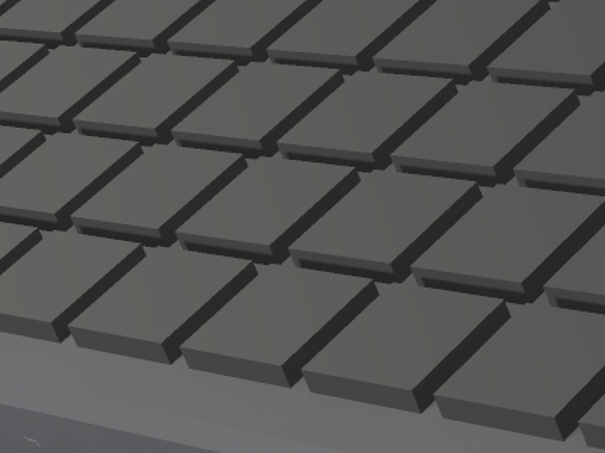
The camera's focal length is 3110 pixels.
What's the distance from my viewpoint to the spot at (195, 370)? ~34 cm
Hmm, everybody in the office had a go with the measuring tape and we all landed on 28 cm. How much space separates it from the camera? 28 cm
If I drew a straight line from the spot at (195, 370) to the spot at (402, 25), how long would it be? ~6 cm
